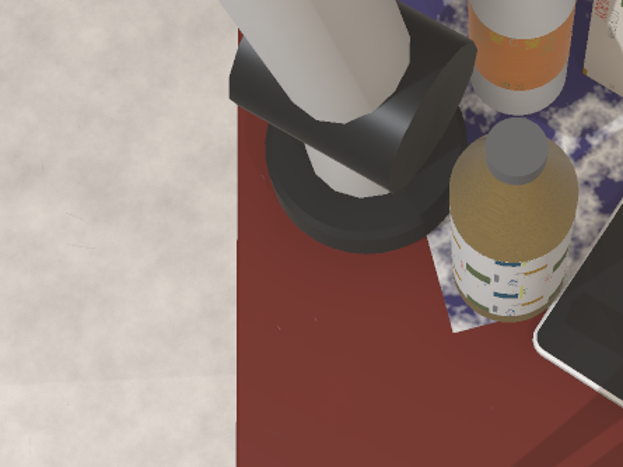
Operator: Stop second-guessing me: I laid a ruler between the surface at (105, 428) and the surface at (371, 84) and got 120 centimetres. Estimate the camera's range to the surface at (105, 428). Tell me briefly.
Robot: 208.4 centimetres.
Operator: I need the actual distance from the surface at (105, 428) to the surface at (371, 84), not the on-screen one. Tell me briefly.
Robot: Based on your figure, 120 centimetres.
